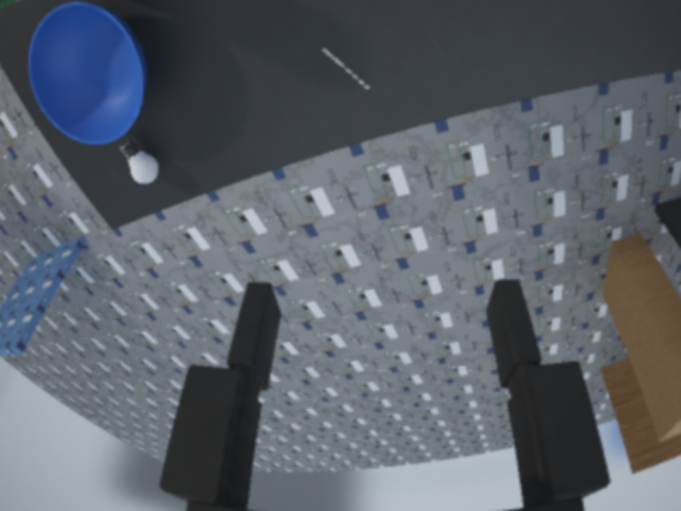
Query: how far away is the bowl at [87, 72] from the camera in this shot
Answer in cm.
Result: It's roughly 32 centimetres from the lens.
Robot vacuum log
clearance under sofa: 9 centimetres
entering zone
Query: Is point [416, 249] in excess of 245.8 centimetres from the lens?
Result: nope
